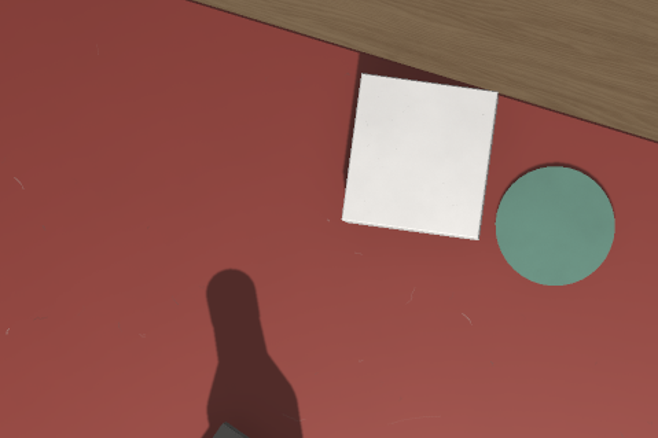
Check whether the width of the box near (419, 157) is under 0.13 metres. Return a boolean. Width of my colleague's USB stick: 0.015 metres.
True
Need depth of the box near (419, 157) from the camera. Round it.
1.17 metres.
